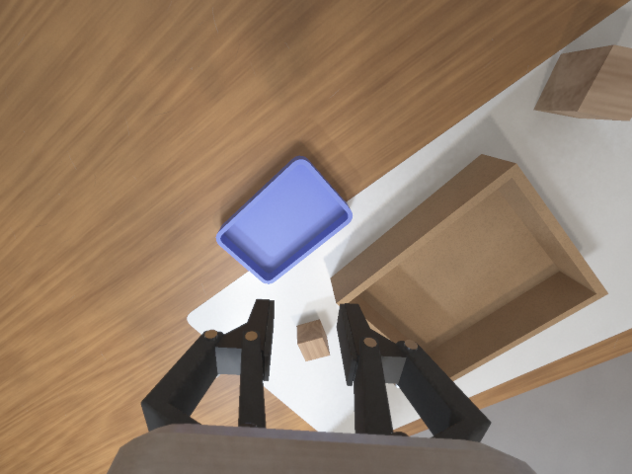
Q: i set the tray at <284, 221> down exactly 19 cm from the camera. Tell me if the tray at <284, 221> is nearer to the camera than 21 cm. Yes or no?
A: yes
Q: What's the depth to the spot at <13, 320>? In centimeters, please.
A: 20.5 cm
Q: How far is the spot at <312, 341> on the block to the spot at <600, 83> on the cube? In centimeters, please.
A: 21 cm
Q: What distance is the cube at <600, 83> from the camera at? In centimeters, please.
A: 15 cm
